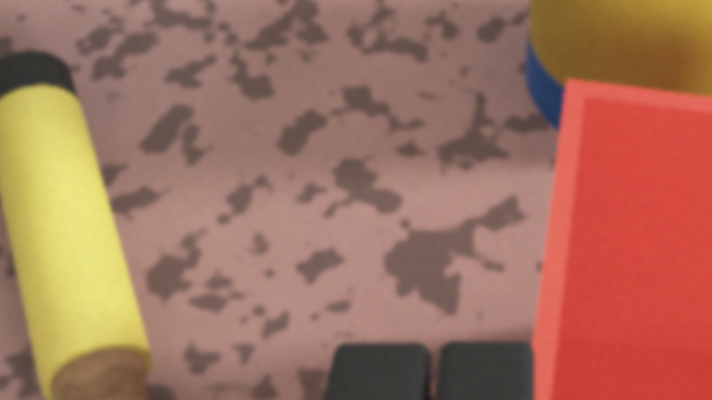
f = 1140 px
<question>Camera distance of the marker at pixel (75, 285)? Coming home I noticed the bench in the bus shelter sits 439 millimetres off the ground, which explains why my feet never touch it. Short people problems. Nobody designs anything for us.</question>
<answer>Approx. 217 millimetres.</answer>
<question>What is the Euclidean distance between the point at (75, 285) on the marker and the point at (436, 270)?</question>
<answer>Approx. 69 millimetres.</answer>
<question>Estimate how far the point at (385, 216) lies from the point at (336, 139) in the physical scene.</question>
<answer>Approx. 24 millimetres.</answer>
